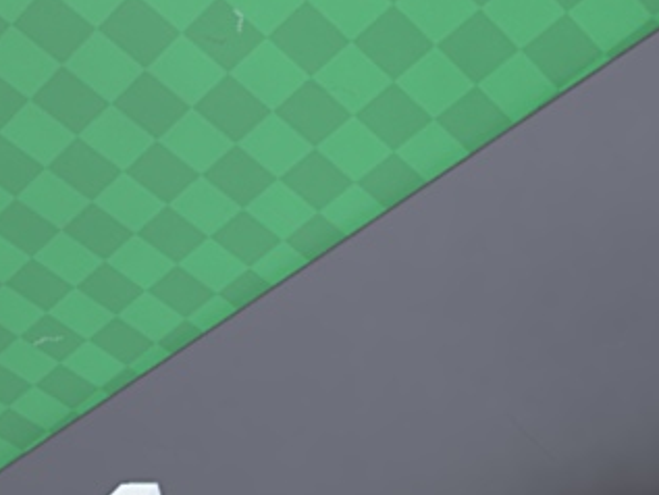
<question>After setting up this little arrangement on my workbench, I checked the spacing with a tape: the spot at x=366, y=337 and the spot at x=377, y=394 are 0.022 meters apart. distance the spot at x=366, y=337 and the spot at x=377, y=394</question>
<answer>0.022 meters</answer>
